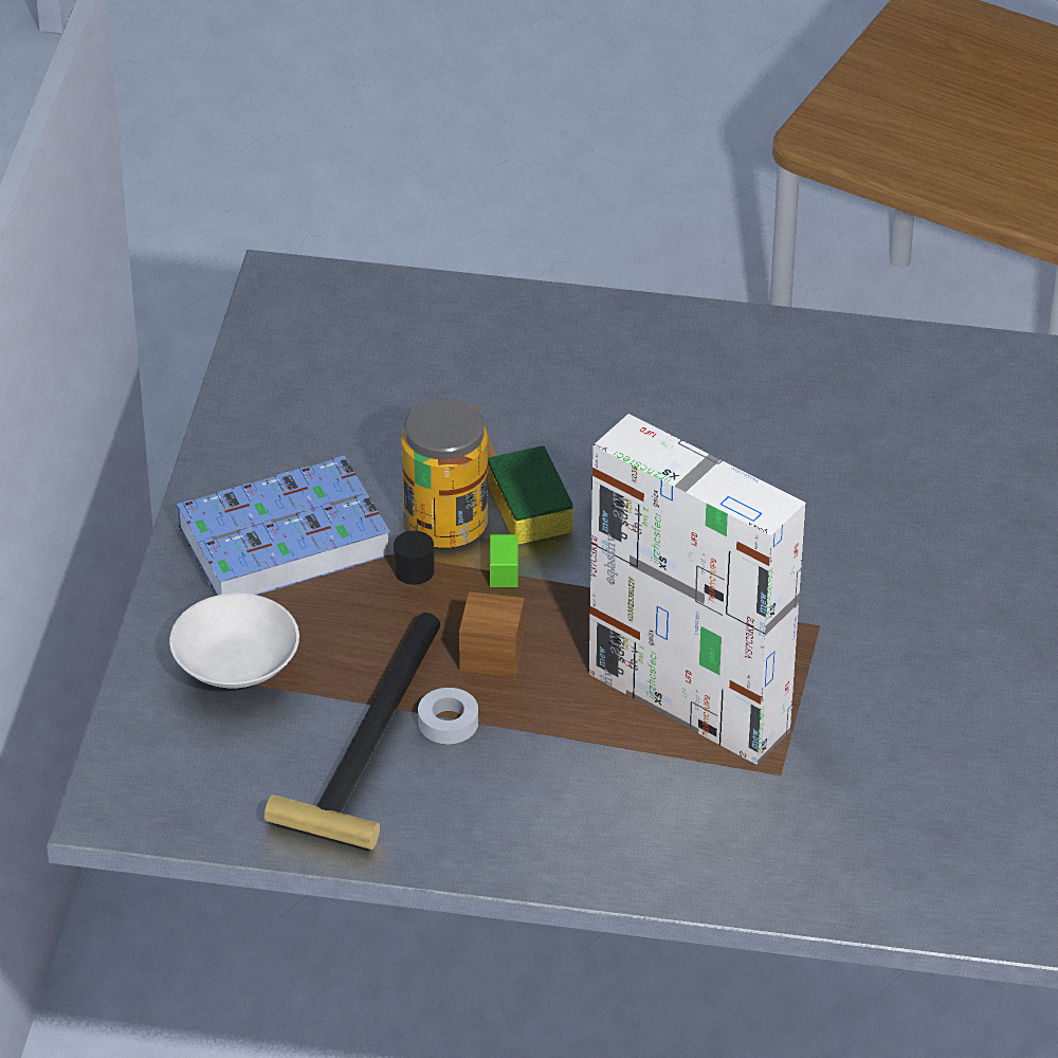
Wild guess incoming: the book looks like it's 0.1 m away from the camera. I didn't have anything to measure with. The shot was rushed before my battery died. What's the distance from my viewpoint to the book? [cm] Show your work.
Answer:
True size ≈ 19.4 cm
Endpoints: (195, 555), (373, 503)
Size in the image = √((373 − 195)² + (555 − 503)²) = 185 px
Focal length ≈ 4020 px
Distance from the camera = focal length × true size ÷ size in the image = 4020 × 19.4 ÷ 185 = 421.6 cm
